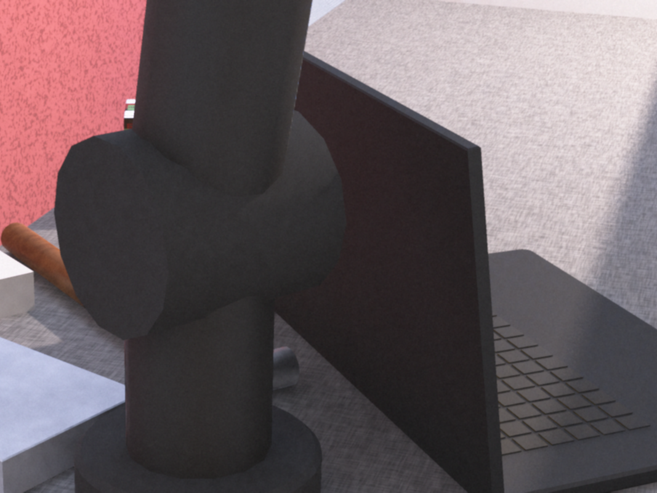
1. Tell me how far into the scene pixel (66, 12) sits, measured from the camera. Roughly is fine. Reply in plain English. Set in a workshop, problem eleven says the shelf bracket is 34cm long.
215cm, roughly.
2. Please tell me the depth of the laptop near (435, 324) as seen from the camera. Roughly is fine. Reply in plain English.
Estimated at 90cm.
